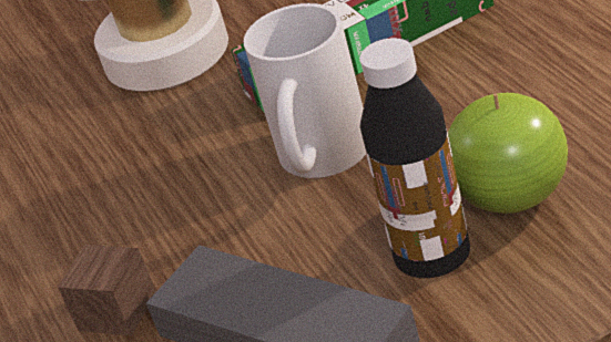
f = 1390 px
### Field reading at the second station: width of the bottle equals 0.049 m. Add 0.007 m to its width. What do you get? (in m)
0.056

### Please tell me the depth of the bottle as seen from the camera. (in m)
0.809

